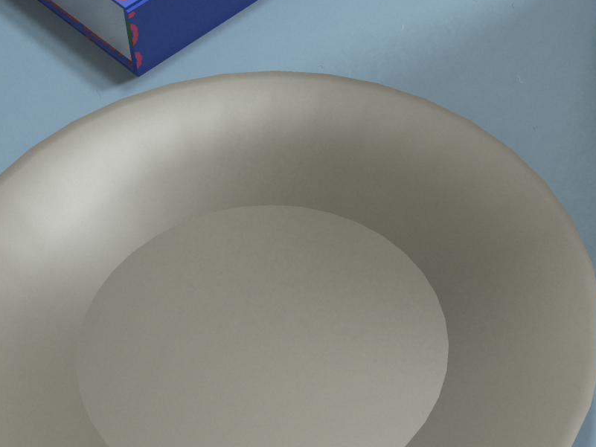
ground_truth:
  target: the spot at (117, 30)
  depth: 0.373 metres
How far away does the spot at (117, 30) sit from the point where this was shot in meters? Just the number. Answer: 0.373
